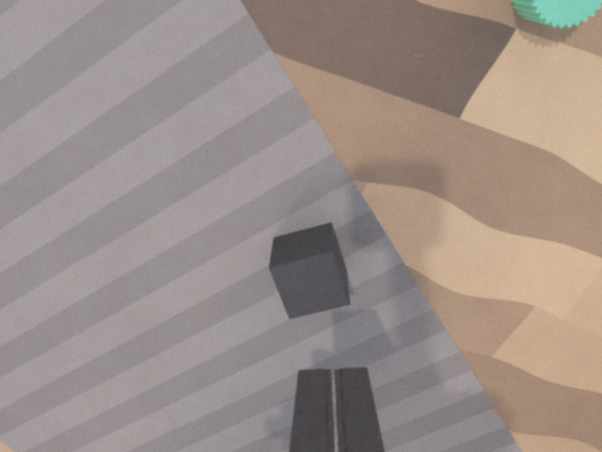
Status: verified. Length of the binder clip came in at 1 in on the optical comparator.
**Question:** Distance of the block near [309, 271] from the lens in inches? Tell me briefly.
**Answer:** The block near [309, 271] sits about 7.8 in away.

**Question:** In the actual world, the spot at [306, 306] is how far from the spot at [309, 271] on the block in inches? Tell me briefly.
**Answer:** My estimate is 0.7 in.

